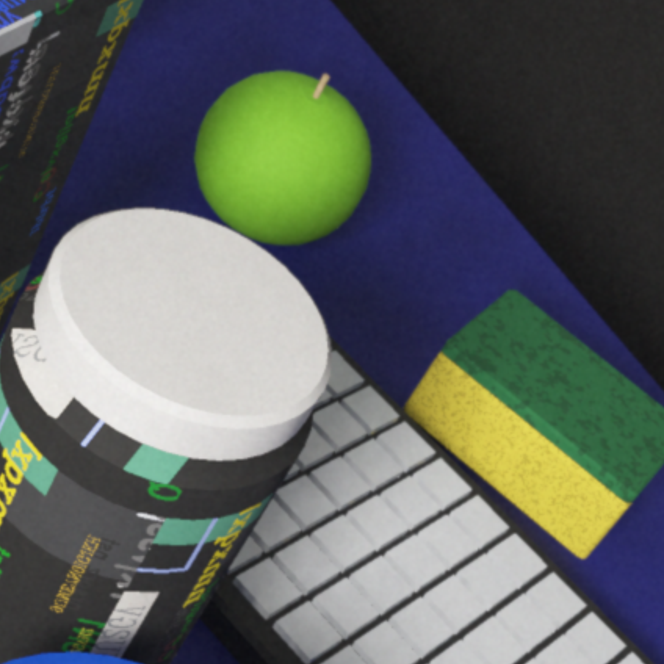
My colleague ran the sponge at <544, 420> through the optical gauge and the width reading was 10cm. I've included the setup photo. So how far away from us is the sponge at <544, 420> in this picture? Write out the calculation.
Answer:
Actual size ≈ 10.0 cm (from the question)
Edges: (448, 340), (636, 495)
Apparent size = sqrt((636 - 448)^2 + (495 - 340)^2) = 244 px
Focal length ≈ 1700 px
Distance = focal length * actual size / apparent size = 1700 * 10.0 / 244 = 69.7 cm
